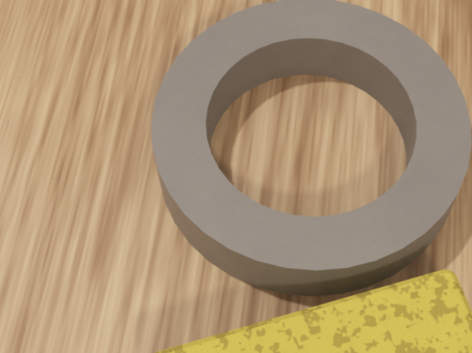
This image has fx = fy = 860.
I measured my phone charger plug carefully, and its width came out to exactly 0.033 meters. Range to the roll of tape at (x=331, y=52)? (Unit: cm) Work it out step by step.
Actual span ~ 11.4 cm
Edge pixels: (159, 87), (453, 203)
Span in pixels = sqrt((453 - 159)**2 + (203 - 87)**2) = 316 px
Distance from the camera = focal length * actual span / span in pixels = 860 * 11.4 / 316 = 31.0 cm
